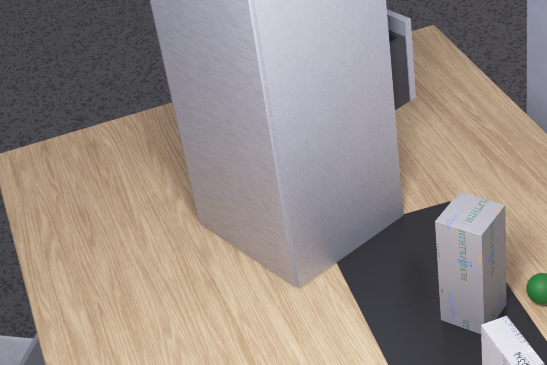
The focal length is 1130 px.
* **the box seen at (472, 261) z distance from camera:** 153 cm
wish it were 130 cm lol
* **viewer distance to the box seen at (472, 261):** 153 cm
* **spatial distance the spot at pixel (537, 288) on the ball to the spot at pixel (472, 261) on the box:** 14 cm
